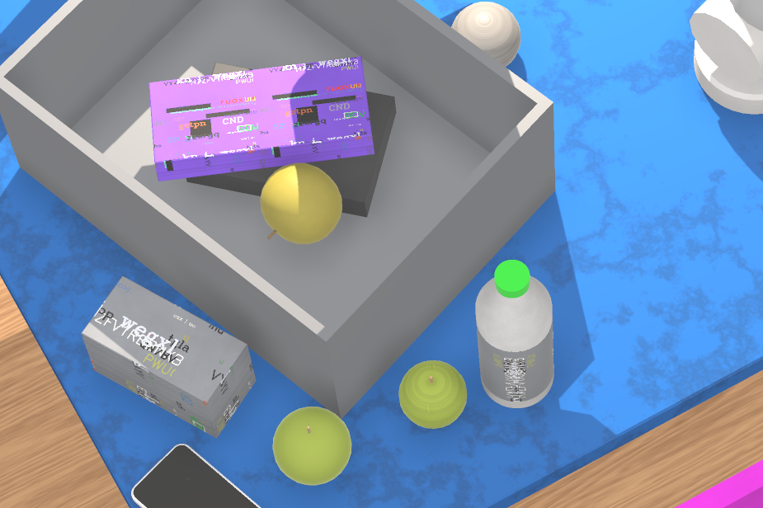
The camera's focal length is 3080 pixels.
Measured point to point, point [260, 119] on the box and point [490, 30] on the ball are 0.2 meters apart.
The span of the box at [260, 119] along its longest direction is 0.2 meters.
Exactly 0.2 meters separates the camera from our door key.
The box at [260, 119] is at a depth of 2.8 meters.
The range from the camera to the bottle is 2.6 meters.
